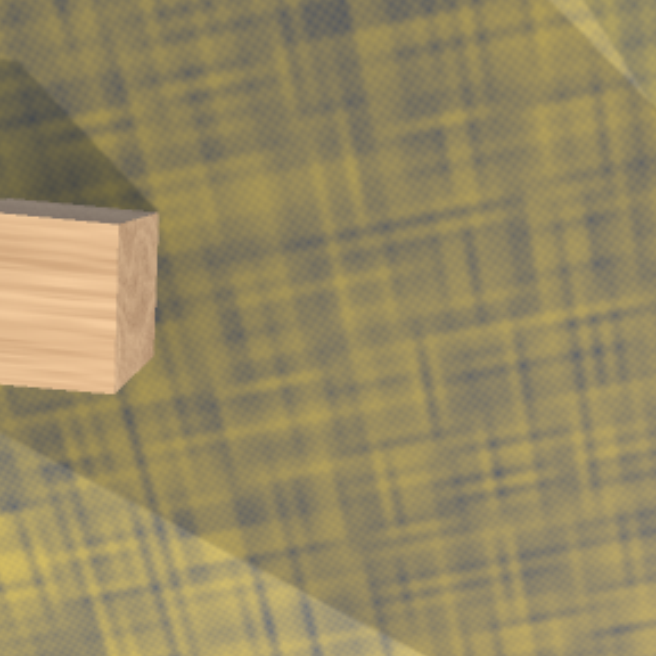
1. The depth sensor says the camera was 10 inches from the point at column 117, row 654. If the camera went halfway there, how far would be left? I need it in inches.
5 inches
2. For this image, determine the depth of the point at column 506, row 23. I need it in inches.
~8.5 inches
